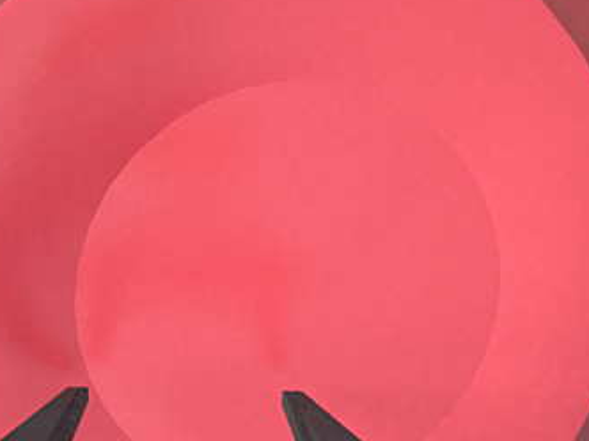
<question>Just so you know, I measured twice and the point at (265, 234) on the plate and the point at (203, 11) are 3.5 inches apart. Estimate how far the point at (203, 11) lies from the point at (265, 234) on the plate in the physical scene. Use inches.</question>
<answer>According to the information above, 3.5 inches.</answer>
